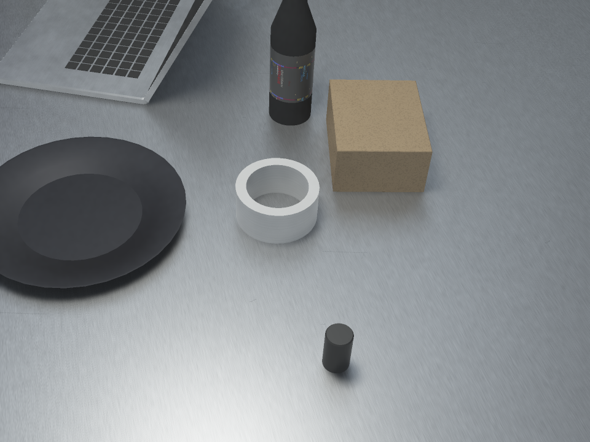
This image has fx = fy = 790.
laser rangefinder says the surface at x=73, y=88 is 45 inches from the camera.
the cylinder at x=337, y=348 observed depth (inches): 32
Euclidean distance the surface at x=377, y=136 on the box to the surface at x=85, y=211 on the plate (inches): 15
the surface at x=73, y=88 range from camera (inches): 45
